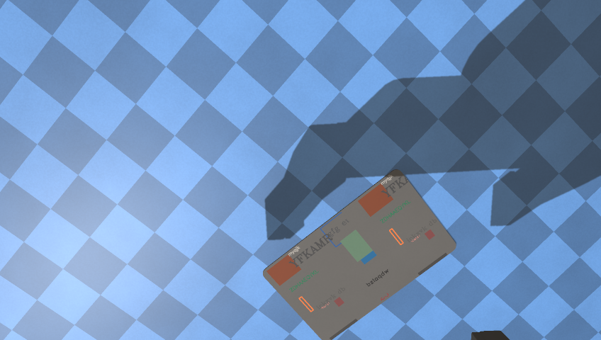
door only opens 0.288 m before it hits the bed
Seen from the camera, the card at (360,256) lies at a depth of 0.206 m.
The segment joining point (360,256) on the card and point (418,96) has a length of 0.083 m.
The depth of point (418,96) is 0.19 m.
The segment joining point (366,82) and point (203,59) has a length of 0.074 m.
